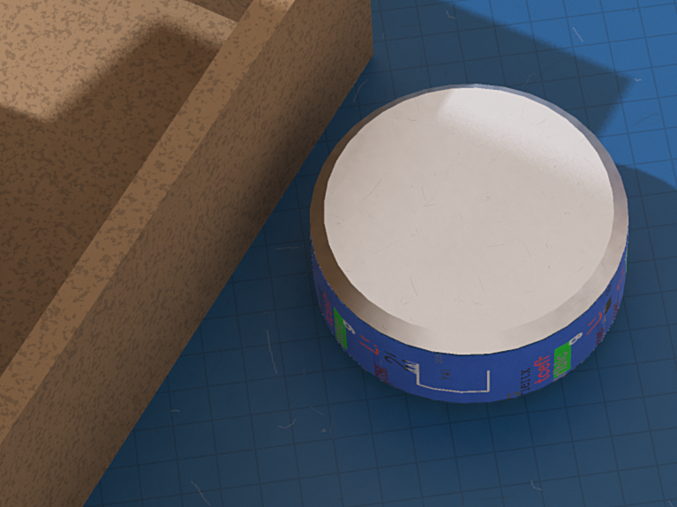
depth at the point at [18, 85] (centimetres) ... 98.4
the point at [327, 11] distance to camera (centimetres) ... 93.5
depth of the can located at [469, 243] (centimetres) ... 91.3
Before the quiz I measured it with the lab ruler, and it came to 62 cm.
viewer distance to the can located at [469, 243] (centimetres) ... 62
